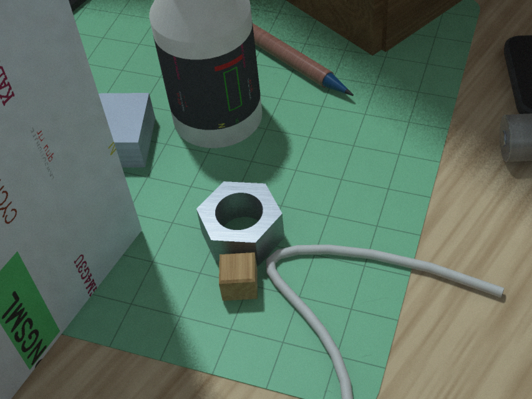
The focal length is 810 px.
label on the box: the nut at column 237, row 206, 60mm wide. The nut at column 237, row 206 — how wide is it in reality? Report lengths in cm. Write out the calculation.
Real span = 6.0 cm (given)
So the width is 6.0 cm.
